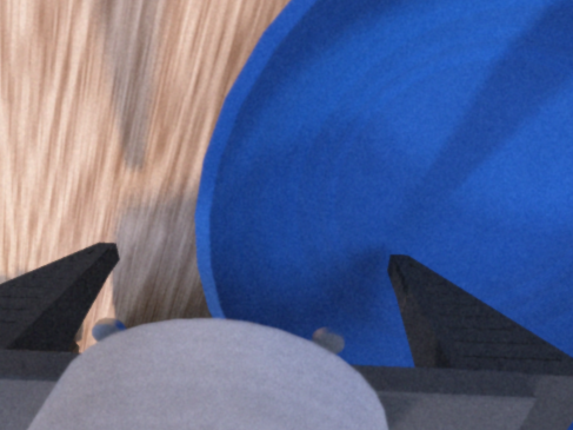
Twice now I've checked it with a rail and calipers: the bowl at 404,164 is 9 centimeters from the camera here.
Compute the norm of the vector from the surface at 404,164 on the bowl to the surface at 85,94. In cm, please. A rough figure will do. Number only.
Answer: 8
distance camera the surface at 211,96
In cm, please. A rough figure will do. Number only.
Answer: 9
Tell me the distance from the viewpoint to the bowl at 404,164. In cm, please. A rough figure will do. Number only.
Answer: 9
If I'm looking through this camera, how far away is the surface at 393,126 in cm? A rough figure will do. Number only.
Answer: 9
